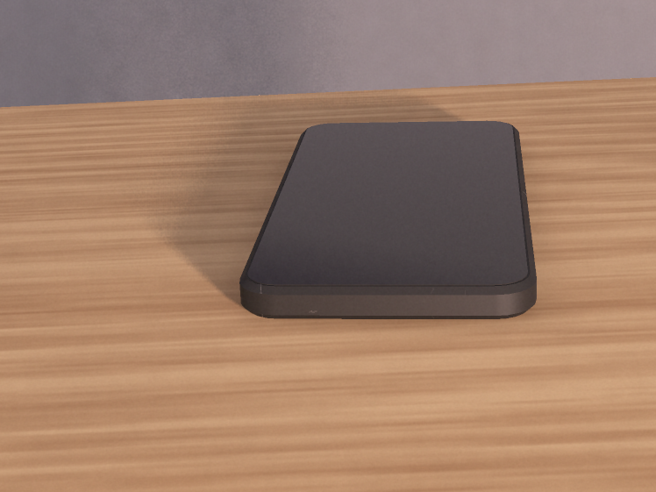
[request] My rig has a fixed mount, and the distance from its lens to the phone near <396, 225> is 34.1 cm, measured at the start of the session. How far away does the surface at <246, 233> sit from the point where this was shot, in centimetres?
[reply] around 36.5 cm
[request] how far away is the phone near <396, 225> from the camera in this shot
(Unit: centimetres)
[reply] 34.1 cm
